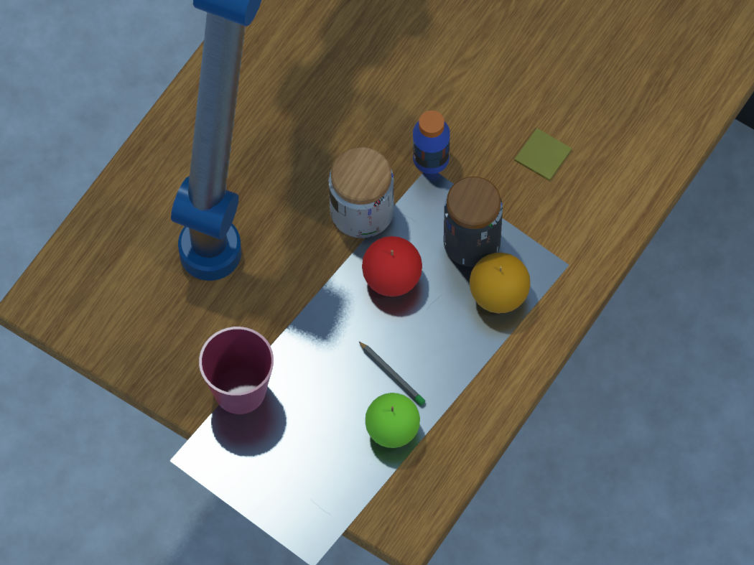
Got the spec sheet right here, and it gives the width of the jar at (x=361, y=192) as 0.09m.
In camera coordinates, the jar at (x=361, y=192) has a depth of 4.74m.
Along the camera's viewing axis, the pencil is 4.75m out.
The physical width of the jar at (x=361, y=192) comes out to 0.09m.
